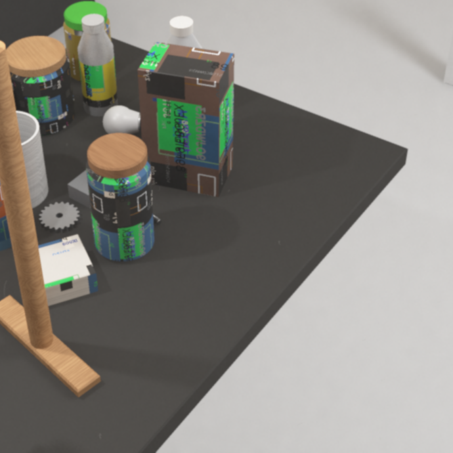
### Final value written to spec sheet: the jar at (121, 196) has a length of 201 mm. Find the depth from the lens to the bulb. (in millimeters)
It's 1697 millimetres away.

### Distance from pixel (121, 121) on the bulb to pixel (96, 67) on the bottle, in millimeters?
It comes to 110 millimetres.

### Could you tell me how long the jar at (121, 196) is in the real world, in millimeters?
201 millimetres end to end.

